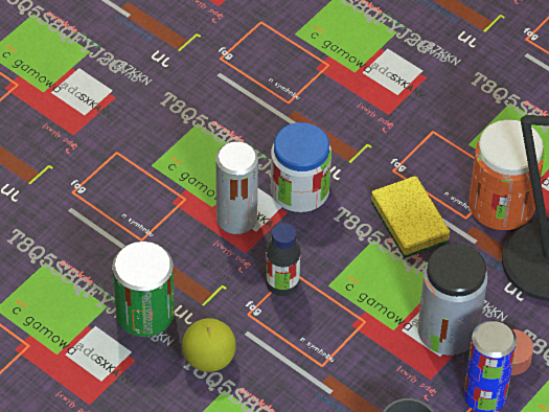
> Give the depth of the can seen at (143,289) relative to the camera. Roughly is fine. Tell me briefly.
The can seen at (143,289) sits 289 centimetres from the camera.
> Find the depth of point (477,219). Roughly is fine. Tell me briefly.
Point (477,219) sits 309 centimetres from the camera.
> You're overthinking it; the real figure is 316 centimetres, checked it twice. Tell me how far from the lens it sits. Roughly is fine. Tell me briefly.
The z-distance from the camera to point (477,219) is 316 centimetres.
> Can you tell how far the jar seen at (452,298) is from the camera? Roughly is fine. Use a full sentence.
The camera sees the jar seen at (452,298) at a depth of 294 centimetres.
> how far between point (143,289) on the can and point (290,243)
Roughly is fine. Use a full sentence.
From point (143,289) on the can to point (290,243) it is 20 centimetres.
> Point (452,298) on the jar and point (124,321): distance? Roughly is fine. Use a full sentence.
The segment joining point (452,298) on the jar and point (124,321) has a length of 42 centimetres.
